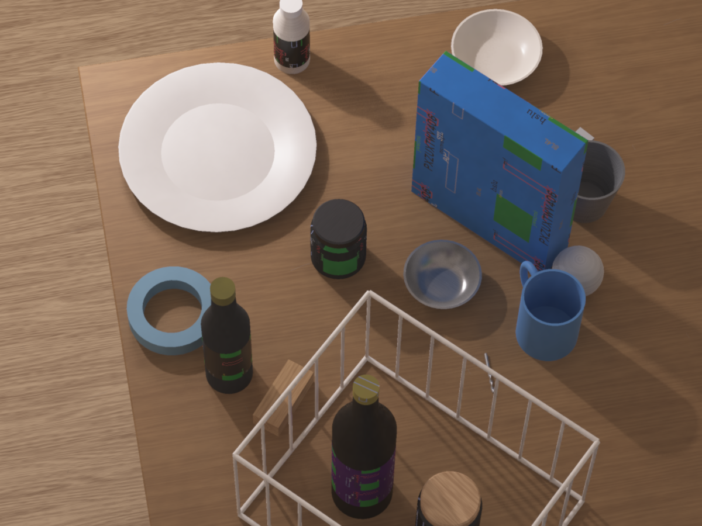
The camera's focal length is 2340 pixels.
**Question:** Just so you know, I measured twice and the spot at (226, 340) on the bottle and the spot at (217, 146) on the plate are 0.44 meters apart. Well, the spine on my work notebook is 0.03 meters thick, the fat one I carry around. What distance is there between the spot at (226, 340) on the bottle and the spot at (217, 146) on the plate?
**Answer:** 0.44 meters.

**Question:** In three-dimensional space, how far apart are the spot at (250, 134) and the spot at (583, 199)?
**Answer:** 0.52 meters.

